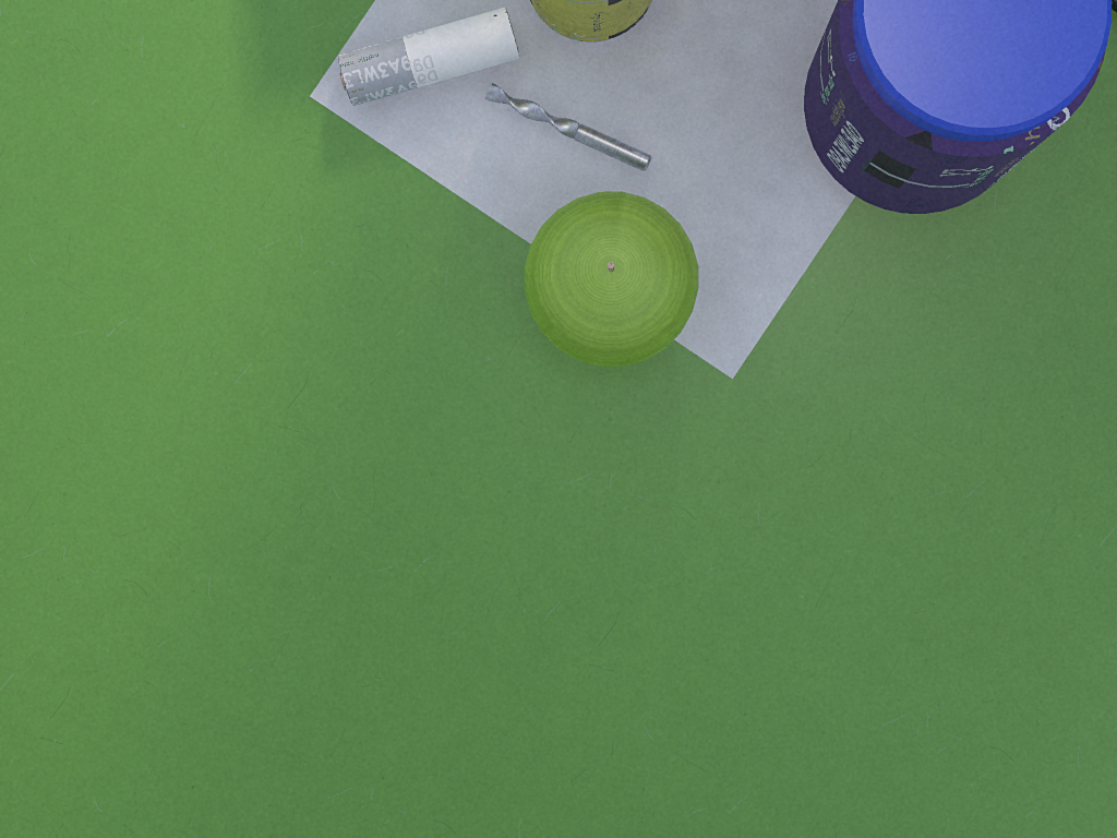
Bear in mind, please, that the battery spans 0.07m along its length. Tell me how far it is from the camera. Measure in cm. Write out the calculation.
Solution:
Actual size = 7.0 cm, as given
Edge pixels: (341, 81), (512, 32)
Size in the image = √((512 - 341)² + (81 - 32)²) = 178 px
Focal length ≈ 1840 px
Depth = focal length · actual size / size in the image = 1840 · 7.0 / 178 = 72.4 cm
